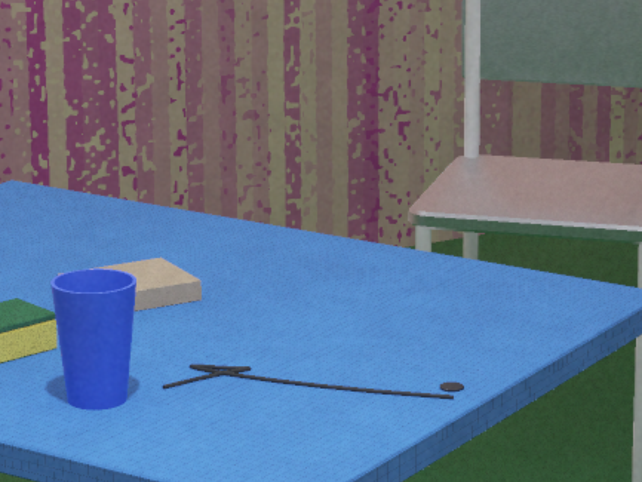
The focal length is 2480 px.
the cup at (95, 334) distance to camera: 212 centimeters
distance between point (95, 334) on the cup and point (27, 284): 40 centimeters
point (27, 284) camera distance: 250 centimeters
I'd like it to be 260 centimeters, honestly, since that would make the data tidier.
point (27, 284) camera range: 250 centimeters
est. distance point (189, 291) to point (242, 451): 41 centimeters
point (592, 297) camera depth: 245 centimeters
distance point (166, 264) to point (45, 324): 23 centimeters
